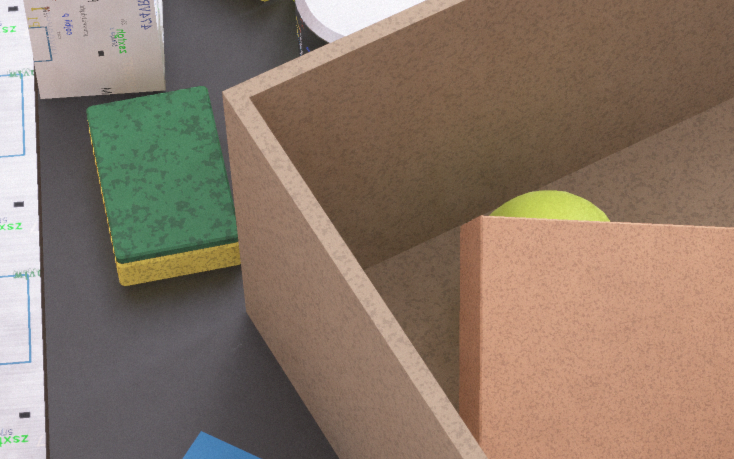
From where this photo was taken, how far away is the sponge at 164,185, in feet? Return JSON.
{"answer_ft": 5.7}
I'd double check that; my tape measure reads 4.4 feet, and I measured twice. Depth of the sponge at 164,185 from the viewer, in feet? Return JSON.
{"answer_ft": 4.4}
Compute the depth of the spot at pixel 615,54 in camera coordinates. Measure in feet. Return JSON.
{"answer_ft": 4.3}
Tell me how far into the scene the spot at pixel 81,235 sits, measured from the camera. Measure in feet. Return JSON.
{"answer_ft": 4.4}
